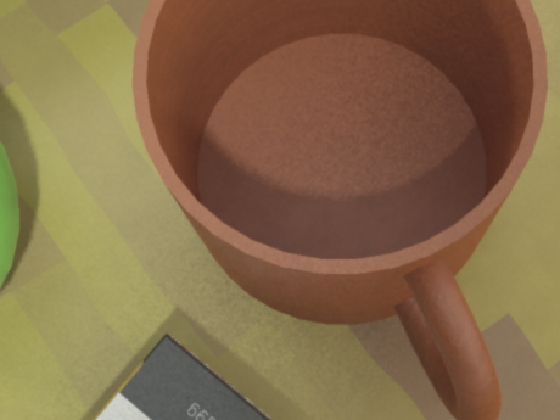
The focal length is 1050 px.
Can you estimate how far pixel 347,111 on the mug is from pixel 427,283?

approximately 9.4 cm

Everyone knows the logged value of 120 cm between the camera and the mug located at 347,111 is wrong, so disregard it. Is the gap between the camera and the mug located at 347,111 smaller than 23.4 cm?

no

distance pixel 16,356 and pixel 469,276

approximately 12.7 cm

